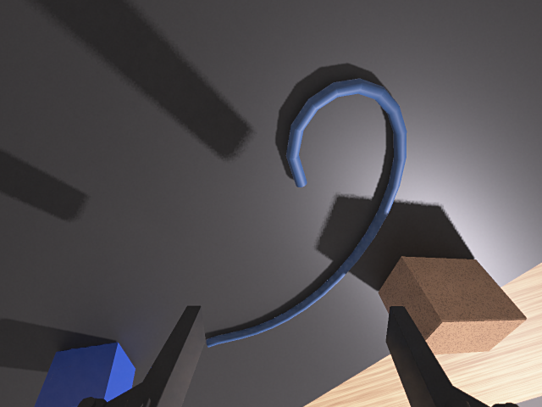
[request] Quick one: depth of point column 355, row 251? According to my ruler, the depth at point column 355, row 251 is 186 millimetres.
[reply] 186 millimetres
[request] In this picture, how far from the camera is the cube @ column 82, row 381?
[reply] around 192 millimetres
